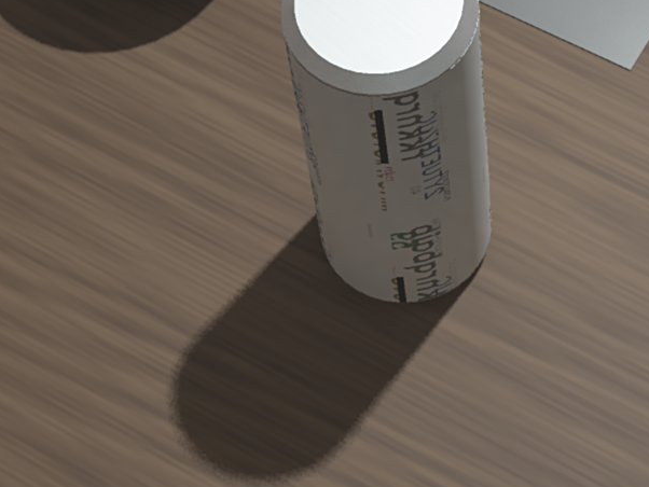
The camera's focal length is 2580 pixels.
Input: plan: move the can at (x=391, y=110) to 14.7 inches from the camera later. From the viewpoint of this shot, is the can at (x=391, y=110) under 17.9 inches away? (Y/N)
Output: N
